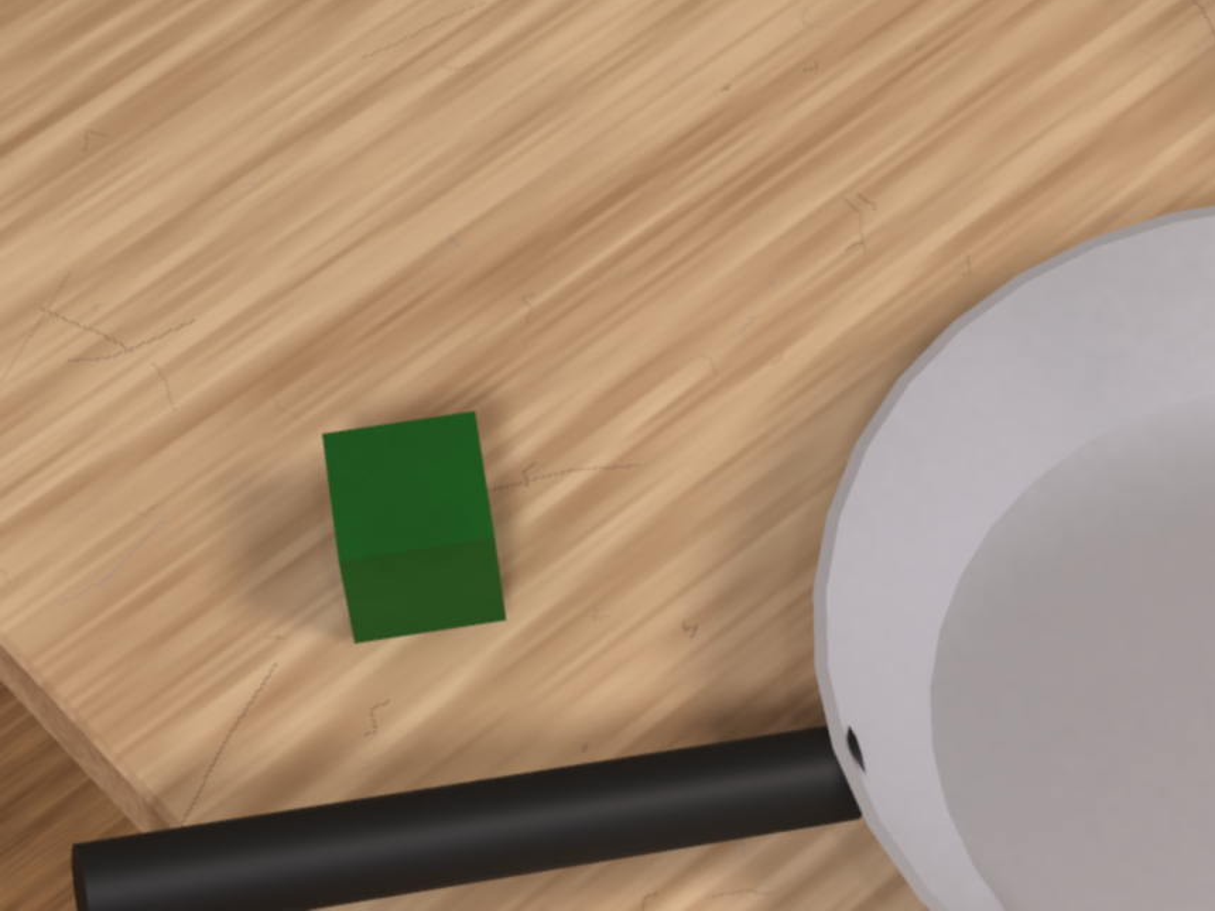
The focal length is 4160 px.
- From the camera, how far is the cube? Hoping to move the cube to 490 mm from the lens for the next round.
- 964 mm
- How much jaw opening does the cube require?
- 36 mm
